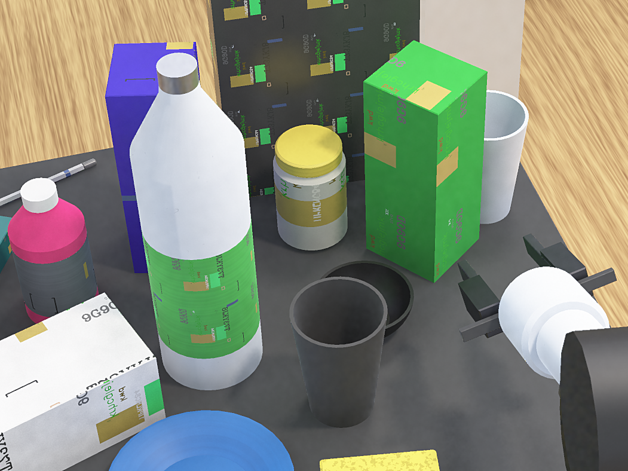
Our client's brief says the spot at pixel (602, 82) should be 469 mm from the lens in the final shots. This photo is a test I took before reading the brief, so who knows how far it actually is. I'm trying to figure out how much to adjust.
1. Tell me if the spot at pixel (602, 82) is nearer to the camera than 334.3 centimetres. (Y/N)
Y.
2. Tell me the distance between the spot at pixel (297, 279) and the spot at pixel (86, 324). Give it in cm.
22.3 centimetres.
